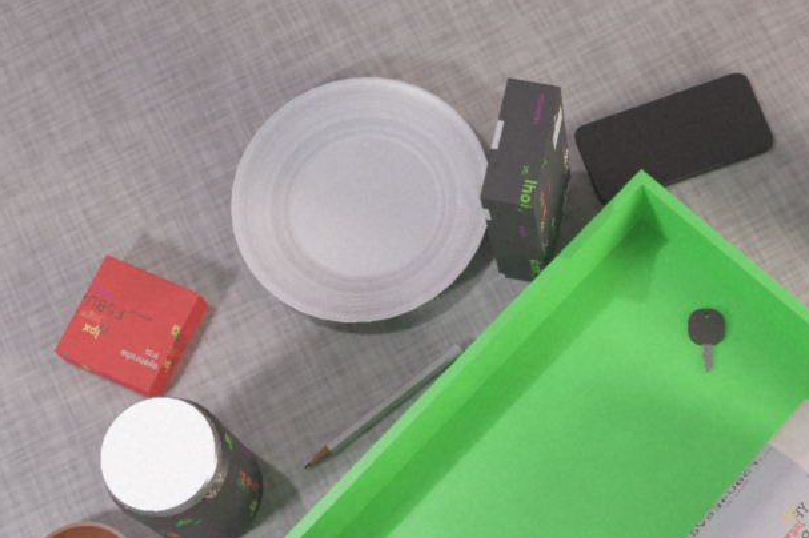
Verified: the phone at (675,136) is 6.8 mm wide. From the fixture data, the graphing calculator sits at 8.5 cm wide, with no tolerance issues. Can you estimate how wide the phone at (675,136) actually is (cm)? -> That 6.8 mm doesn't fit this picture. I'd estimate 6.8 cm.
